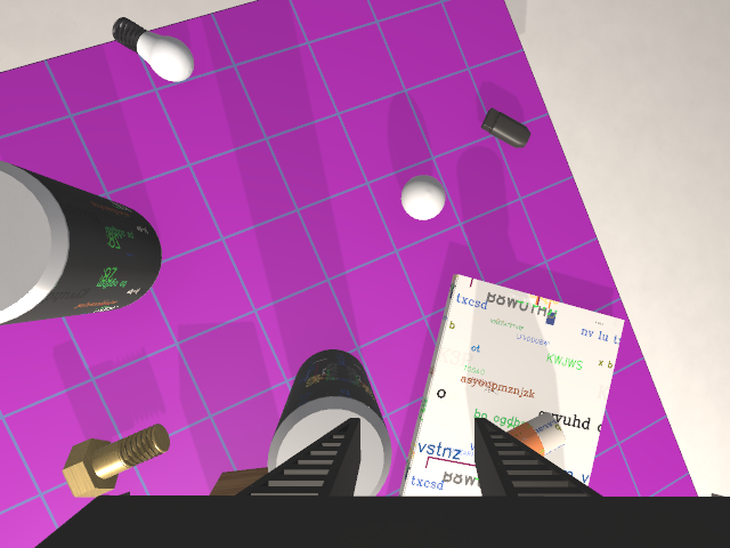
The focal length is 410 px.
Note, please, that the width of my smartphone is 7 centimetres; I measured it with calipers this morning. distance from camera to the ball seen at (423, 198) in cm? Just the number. 28.4
